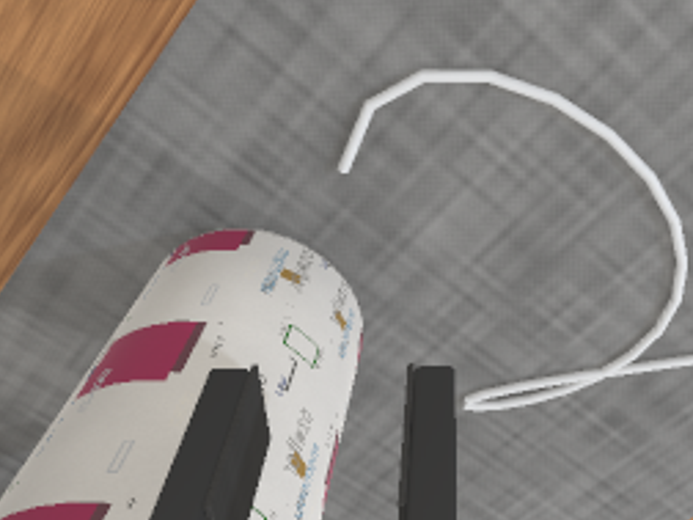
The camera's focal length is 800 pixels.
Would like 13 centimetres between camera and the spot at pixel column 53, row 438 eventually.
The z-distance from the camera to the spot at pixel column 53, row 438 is 17.5 centimetres.
